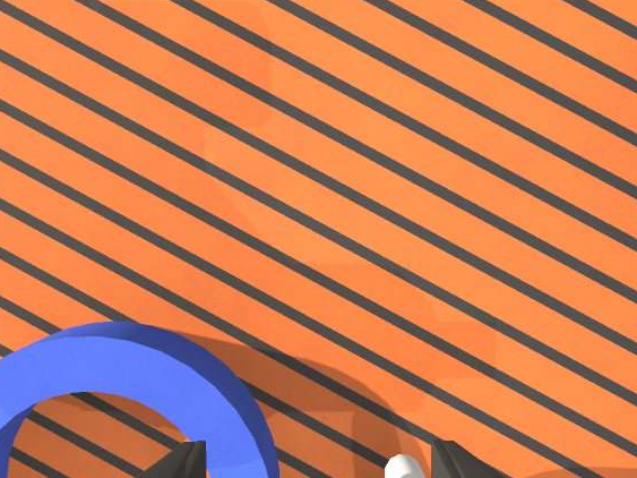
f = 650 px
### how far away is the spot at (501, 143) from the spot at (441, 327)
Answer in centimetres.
6 cm.

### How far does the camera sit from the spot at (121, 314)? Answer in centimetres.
22 cm.

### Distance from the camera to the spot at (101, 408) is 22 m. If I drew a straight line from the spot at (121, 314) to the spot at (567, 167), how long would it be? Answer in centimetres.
15 cm.

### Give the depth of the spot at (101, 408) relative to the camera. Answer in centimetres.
I think there's been a mix-up: it looks like 22 cm, not 22 m.

